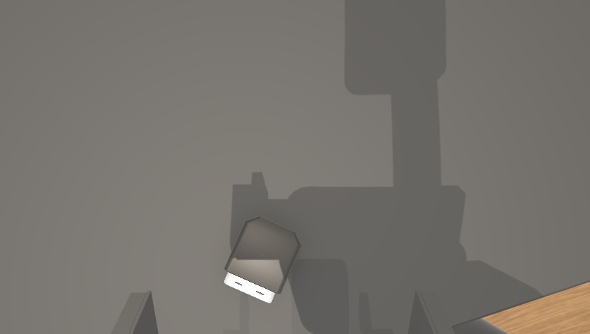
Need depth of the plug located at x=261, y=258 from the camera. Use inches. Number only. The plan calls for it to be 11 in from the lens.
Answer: 9.7
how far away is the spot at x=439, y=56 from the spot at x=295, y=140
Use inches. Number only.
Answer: 4.4
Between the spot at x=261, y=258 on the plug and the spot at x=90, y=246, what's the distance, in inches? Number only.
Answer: 4.3
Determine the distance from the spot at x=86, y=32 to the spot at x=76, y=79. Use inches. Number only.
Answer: 1.3
